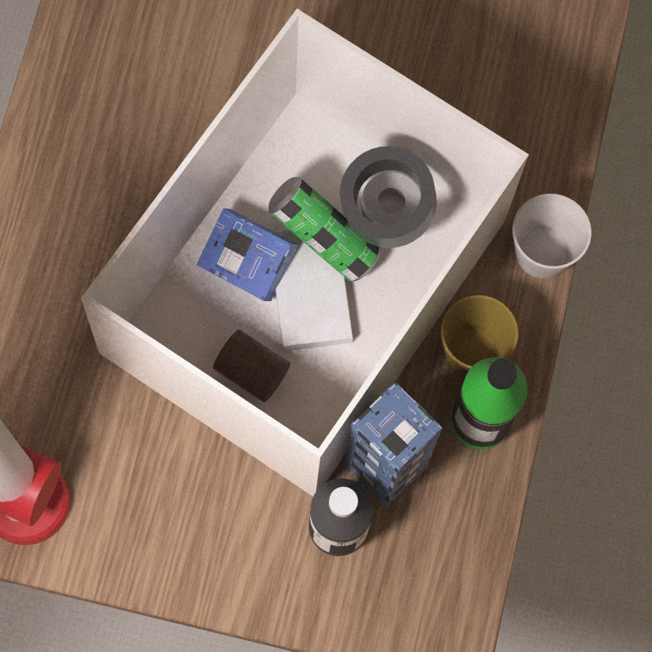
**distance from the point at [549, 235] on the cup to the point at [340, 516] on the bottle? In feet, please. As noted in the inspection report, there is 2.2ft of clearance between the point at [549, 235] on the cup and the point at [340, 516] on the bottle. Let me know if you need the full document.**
2.2ft

